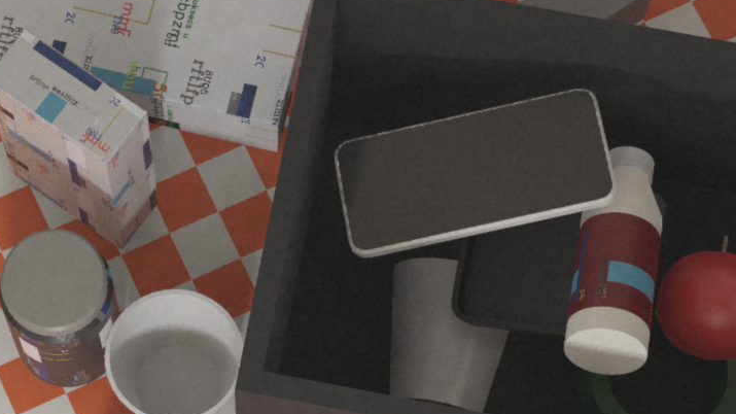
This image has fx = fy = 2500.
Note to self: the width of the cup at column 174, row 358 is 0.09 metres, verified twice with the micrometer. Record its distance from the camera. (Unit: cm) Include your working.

Real size ≈ 9.0 cm (your figure)
Edges: (126, 406), (223, 309)
Size in pixels = sqrt((223 - 126)^2 + (406 - 309)^2) = 137 px
Depth = focal length * real size / size in pixels = 2500 * 9.0 / 137 = 164.2 cm
